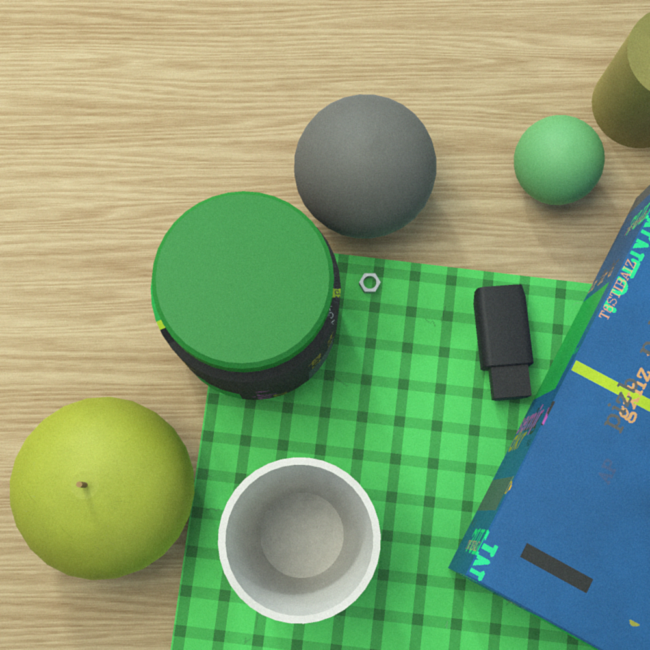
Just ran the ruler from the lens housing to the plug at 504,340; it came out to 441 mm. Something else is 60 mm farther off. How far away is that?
It works out to 501 mm.

